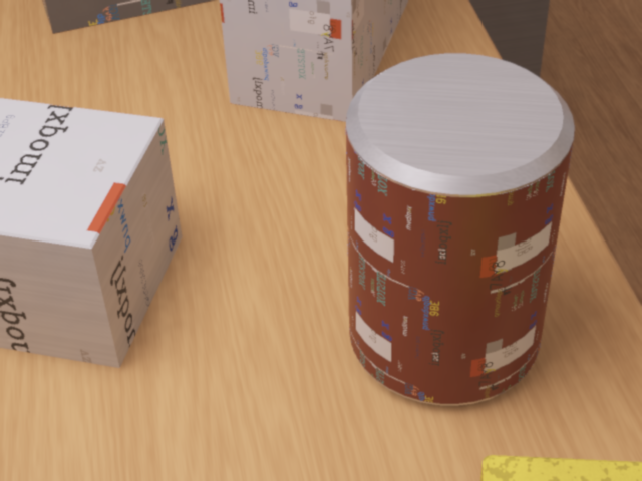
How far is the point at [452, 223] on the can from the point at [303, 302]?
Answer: 121 millimeters
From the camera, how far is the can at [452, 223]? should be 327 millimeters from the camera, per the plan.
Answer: 343 millimeters
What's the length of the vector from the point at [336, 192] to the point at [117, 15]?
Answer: 189 millimeters
